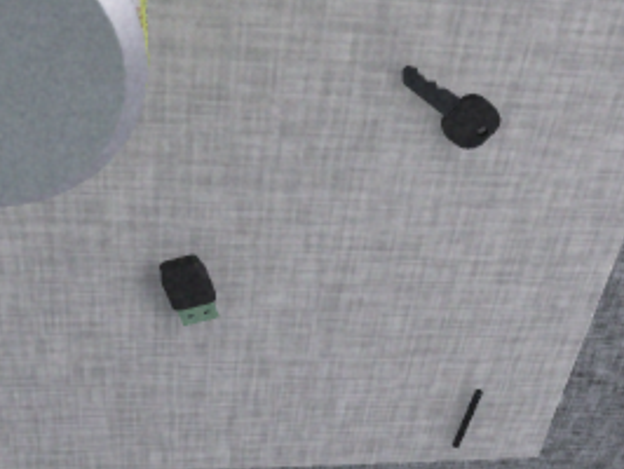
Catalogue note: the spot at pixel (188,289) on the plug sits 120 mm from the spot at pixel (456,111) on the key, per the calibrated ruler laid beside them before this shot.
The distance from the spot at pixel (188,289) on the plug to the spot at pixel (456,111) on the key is 120 mm.
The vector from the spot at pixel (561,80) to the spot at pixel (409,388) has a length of 159 mm.
